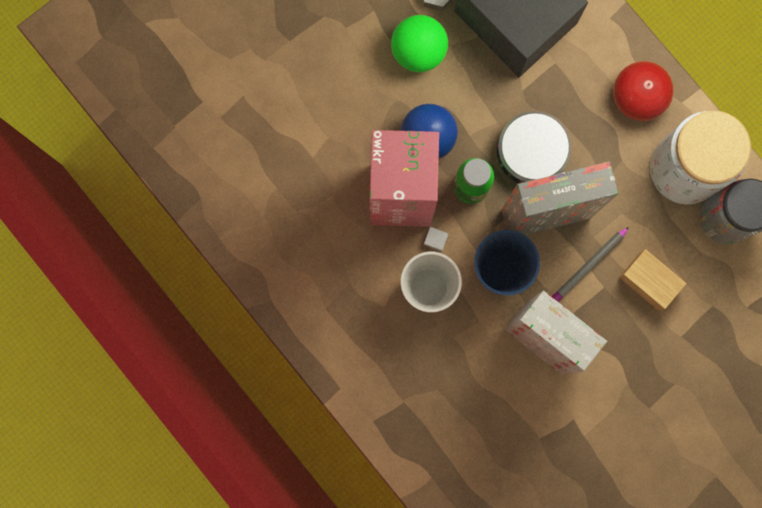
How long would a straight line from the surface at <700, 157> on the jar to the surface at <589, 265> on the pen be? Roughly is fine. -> Roughly 0.2 m.
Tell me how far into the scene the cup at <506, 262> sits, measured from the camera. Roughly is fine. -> Roughly 1.6 m.
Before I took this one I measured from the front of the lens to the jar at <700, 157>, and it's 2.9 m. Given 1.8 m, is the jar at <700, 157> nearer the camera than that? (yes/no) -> No.
